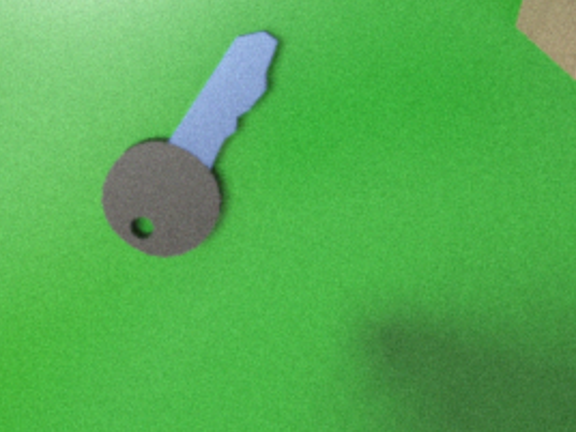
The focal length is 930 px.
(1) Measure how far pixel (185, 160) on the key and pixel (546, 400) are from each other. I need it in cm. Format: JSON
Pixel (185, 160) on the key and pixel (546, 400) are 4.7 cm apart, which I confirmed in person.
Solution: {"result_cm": 4.7}
